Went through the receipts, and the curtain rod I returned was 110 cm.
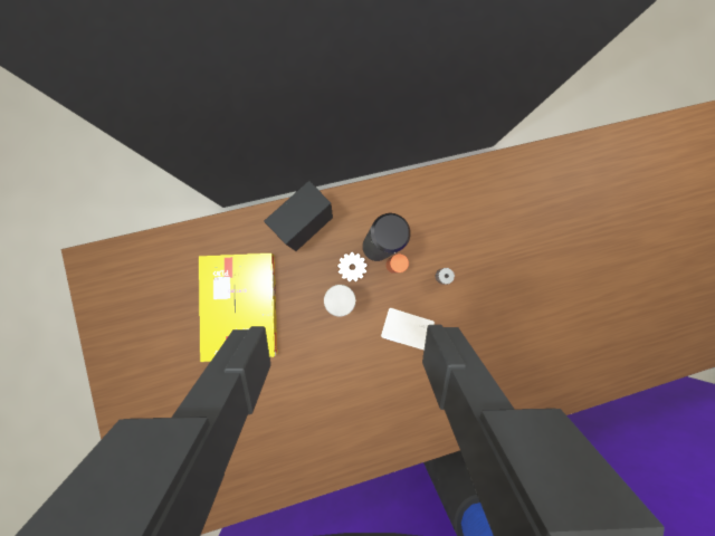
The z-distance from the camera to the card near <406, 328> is 45.2 cm.
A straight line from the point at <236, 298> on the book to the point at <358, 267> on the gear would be 21 cm long.
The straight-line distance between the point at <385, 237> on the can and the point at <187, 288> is 35.5 cm.
